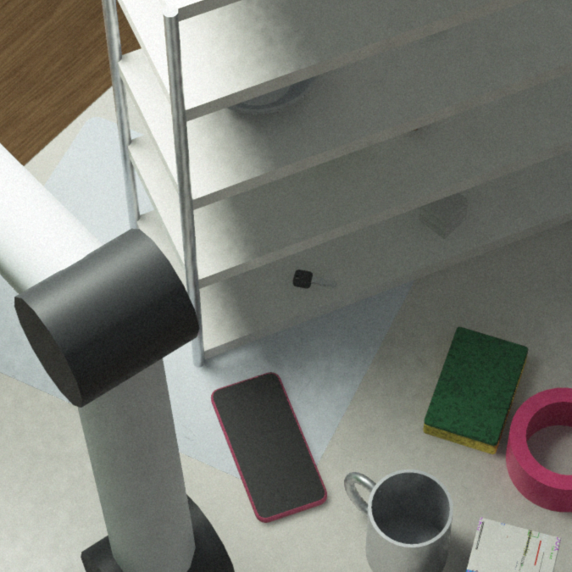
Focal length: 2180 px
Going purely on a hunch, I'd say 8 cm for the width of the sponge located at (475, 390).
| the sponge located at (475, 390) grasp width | 7 cm. |
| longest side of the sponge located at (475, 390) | 11 cm. |
